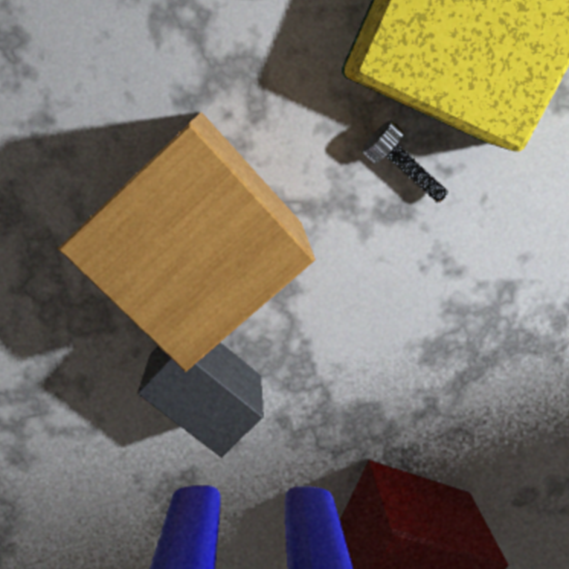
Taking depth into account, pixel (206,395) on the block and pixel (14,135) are 11 centimetres apart.
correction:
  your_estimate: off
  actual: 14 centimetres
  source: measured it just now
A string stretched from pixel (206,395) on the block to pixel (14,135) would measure 14 centimetres.
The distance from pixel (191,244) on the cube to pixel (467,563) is 18.8 centimetres.
